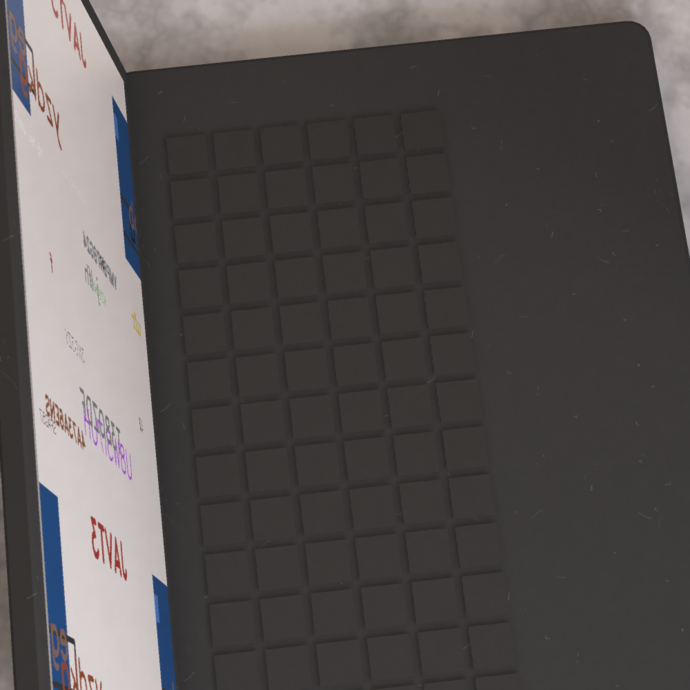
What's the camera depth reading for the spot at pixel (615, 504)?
~72.5 cm
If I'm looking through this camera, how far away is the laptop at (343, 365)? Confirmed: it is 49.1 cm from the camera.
49.1 cm
